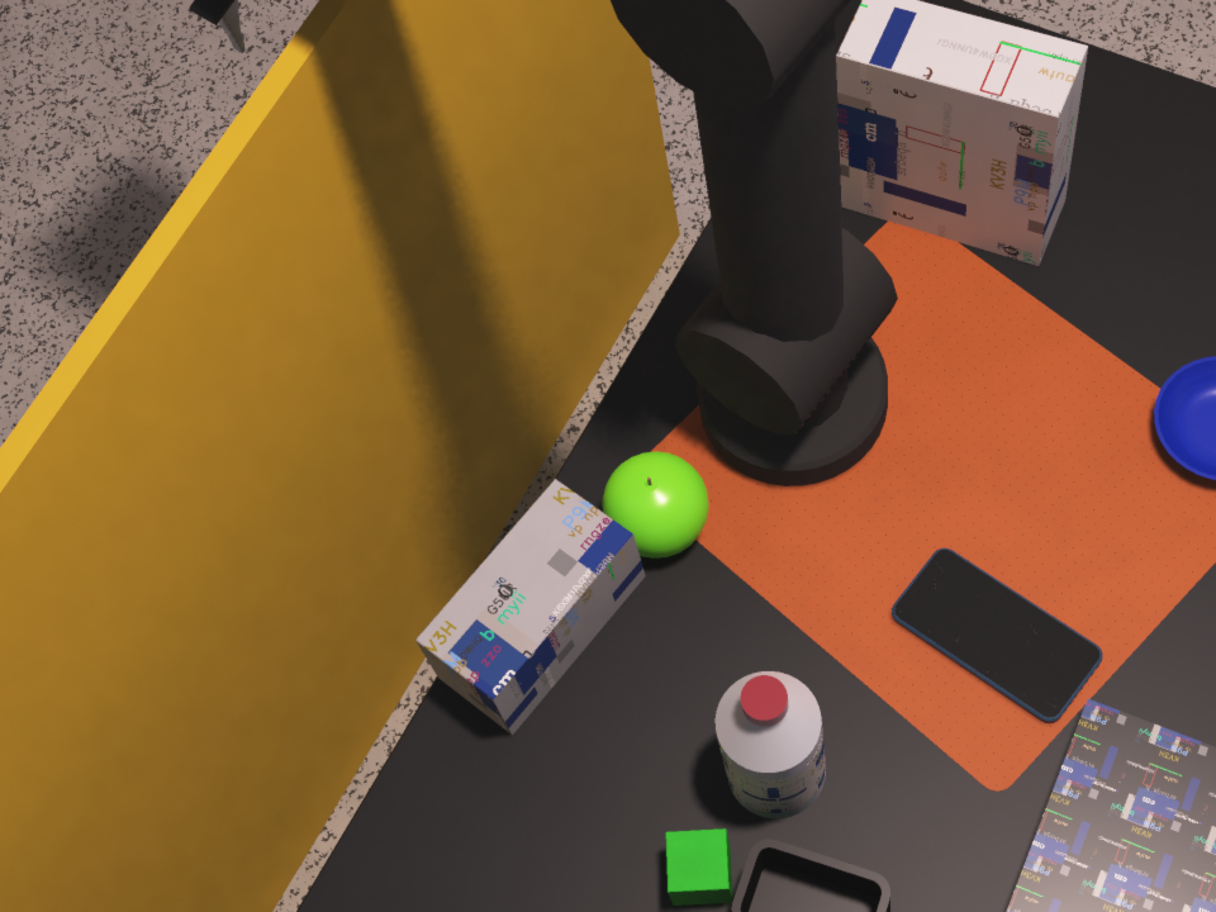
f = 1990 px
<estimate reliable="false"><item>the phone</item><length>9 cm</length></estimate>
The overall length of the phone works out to 14 cm.
